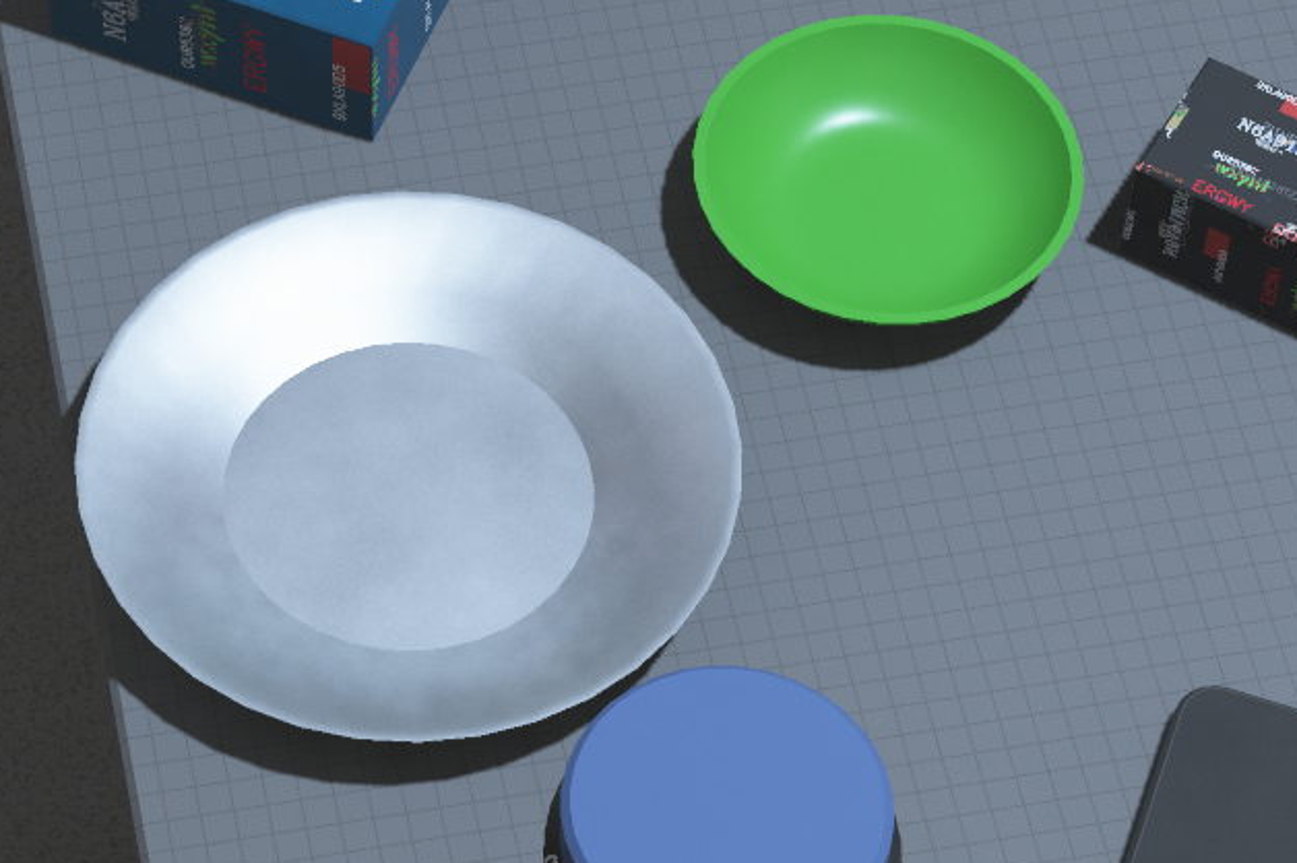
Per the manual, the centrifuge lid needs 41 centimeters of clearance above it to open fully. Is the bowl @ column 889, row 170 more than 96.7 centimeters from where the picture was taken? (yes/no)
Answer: Yes.
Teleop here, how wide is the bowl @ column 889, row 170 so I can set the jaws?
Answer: About 9.8 centimeters.
